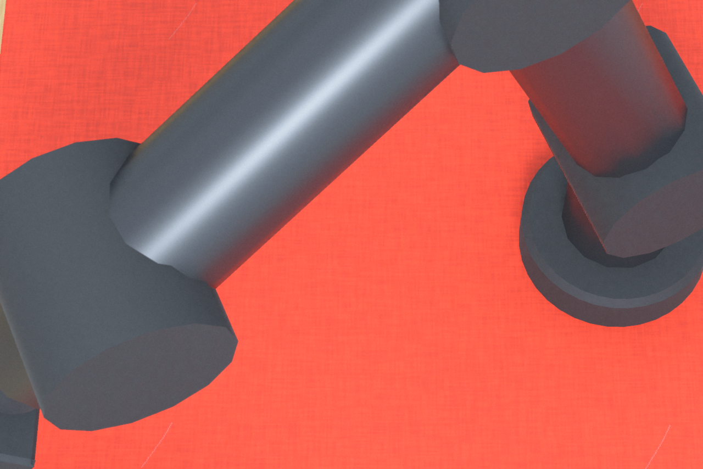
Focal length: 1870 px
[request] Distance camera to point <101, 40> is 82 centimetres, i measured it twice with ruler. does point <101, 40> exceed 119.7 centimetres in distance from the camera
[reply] No
